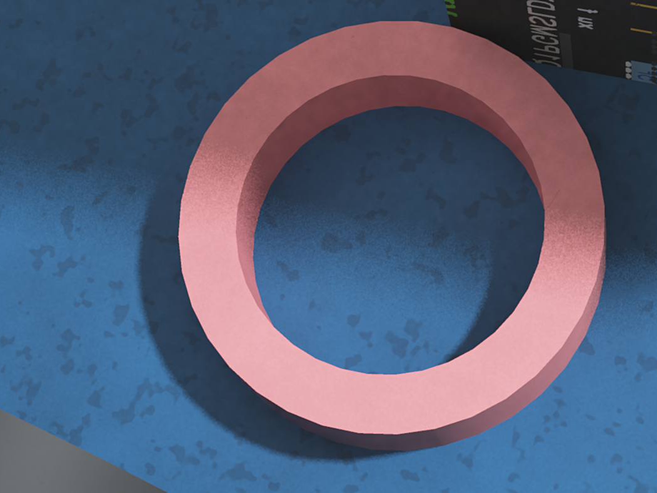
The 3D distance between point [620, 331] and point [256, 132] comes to 0.1 m.
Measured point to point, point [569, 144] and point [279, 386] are 0.09 m apart.
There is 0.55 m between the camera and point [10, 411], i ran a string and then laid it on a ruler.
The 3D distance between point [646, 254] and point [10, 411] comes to 0.17 m.
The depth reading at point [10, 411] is 0.55 m.
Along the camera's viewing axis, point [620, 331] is 0.53 m out.
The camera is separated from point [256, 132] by 0.53 m.
